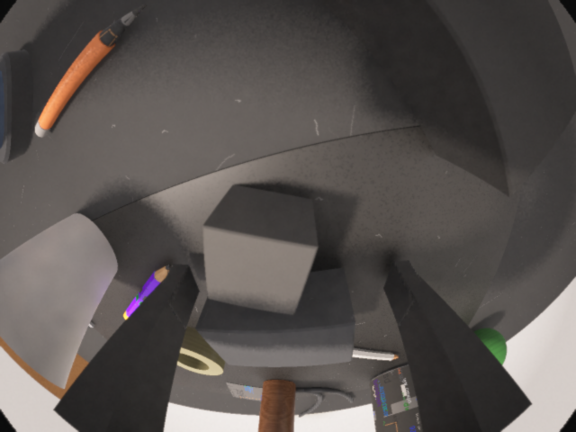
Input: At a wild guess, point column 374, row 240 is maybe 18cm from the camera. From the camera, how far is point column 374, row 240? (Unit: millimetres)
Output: Point column 374, row 240 sits 89 mm from the camera.
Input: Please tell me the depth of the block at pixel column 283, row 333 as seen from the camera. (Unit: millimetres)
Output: The block at pixel column 283, row 333 sits 73 mm from the camera.
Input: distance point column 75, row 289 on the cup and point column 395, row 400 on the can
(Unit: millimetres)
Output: As the crow flies, point column 75, row 289 on the cup to point column 395, row 400 on the can is 257 mm.
